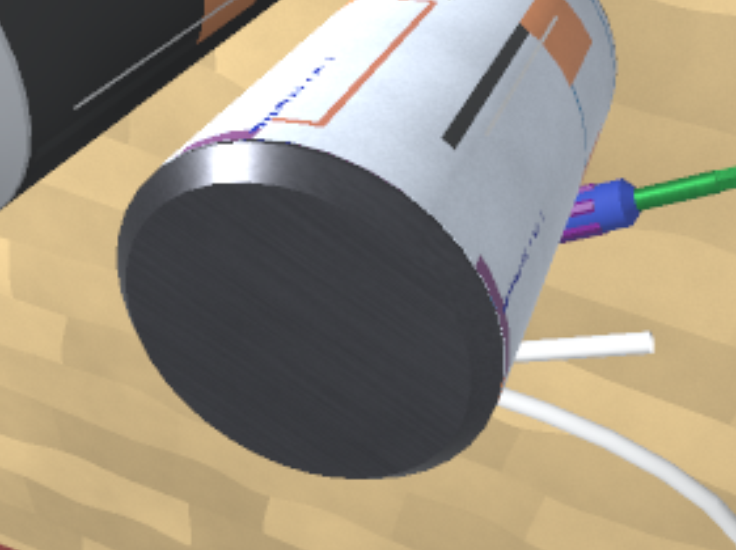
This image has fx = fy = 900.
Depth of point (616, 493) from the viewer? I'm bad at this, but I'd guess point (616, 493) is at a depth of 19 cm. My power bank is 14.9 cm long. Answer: 30.5 cm
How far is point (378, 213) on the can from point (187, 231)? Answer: 3.1 cm
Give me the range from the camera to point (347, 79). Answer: 14.5 cm
